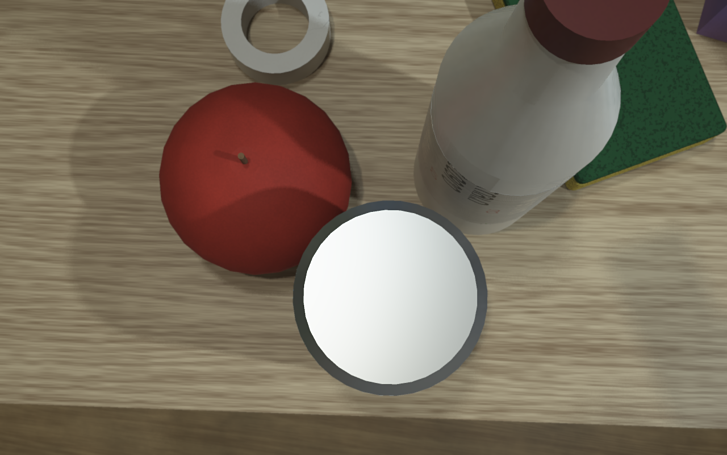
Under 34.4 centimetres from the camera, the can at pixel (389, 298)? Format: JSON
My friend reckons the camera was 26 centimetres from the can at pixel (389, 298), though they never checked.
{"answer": true}
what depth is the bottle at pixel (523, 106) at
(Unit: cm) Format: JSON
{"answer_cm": 24.8}
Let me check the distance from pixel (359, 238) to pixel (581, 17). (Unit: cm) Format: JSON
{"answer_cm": 12.5}
